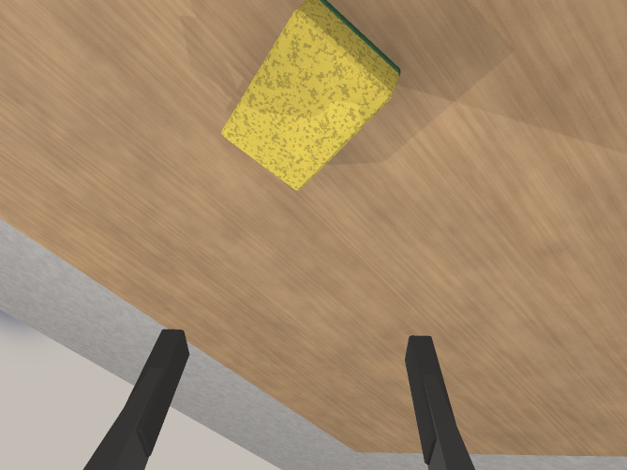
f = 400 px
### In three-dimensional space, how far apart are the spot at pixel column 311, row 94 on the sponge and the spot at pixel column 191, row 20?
10.7 centimetres.

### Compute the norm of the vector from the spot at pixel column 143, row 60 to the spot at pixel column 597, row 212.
36.2 centimetres.

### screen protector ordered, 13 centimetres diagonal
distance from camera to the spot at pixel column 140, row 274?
57.7 centimetres.

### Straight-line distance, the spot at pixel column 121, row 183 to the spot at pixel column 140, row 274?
18 centimetres.

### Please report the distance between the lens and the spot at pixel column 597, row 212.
29.3 centimetres.

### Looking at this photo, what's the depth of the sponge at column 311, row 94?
25.7 centimetres.

